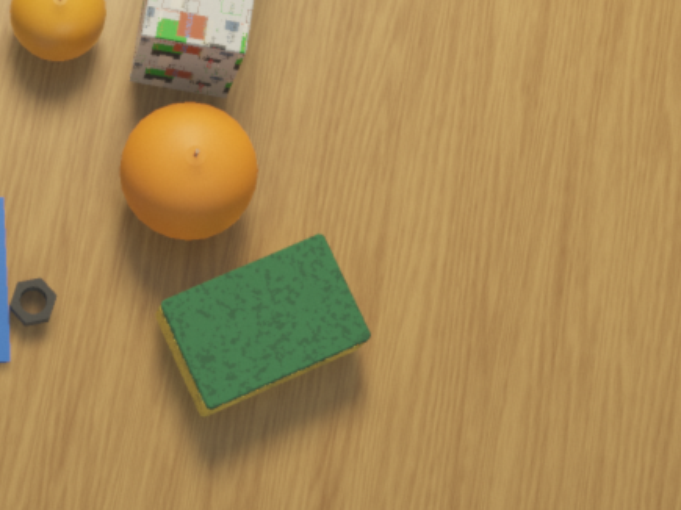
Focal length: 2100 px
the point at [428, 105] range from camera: 1.3 m.
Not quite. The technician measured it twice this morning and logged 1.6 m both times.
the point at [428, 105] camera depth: 1.6 m.
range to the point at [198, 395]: 1.5 m.
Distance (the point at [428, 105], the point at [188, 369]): 0.3 m.
